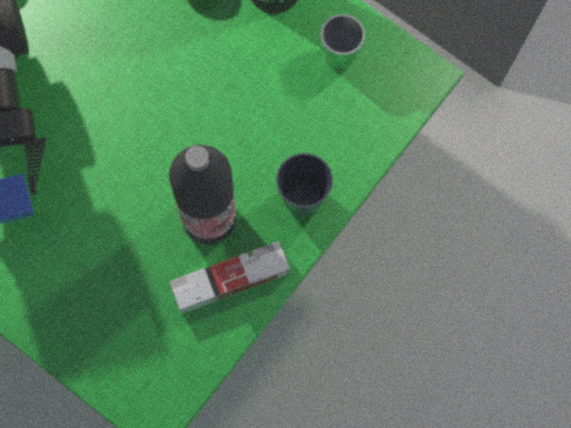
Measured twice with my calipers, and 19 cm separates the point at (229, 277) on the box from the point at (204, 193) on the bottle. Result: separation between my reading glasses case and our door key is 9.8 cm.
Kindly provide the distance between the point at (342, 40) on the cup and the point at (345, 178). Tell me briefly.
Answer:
20 cm
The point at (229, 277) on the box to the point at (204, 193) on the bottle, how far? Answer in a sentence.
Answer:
I get 19 cm.
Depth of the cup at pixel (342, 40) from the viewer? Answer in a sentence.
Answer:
It's 150 cm away.
